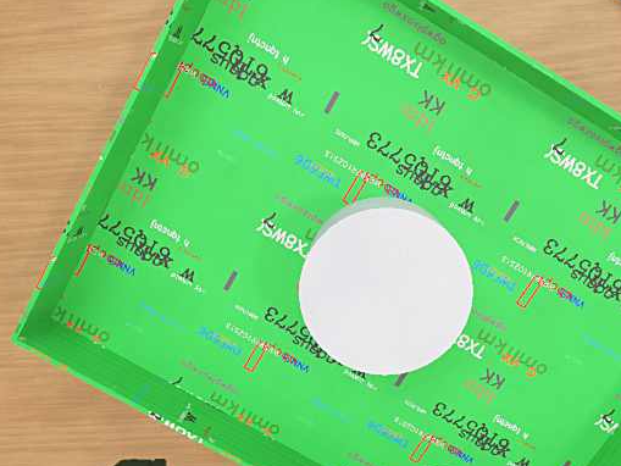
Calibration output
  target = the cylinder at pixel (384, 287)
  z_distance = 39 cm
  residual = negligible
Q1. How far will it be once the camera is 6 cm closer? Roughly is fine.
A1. 33 cm

